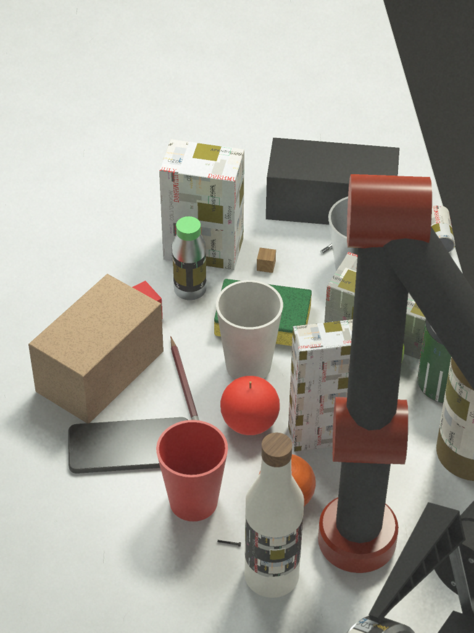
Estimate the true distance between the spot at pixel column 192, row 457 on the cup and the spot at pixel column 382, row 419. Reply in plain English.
Measured point to point, the spot at pixel column 192, row 457 on the cup and the spot at pixel column 382, row 419 are 0.29 meters apart.
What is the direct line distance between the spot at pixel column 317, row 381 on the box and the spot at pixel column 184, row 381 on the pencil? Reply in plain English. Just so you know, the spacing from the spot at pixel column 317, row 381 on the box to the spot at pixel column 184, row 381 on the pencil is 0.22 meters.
In the real scene, the spot at pixel column 317, row 381 on the box and the spot at pixel column 184, row 381 on the pencil are separated by 0.22 meters, point to point.
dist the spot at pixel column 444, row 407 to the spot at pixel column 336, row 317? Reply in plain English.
Measured in 3D, the distance from the spot at pixel column 444, row 407 to the spot at pixel column 336, row 317 is 0.23 meters.
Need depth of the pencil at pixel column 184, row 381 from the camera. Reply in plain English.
The distance from the camera to the pencil at pixel column 184, row 381 is 1.81 meters.
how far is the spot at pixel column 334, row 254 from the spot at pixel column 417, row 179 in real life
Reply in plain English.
A string stretched from the spot at pixel column 417, row 179 to the spot at pixel column 334, row 254 would measure 0.59 meters.
